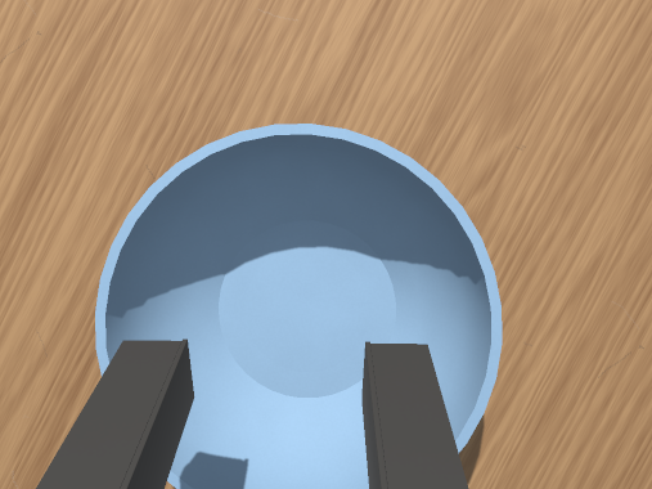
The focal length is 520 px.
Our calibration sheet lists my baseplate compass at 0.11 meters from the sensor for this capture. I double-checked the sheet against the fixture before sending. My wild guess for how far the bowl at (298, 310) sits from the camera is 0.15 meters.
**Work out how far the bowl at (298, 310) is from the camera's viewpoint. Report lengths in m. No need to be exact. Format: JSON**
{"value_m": 0.18}

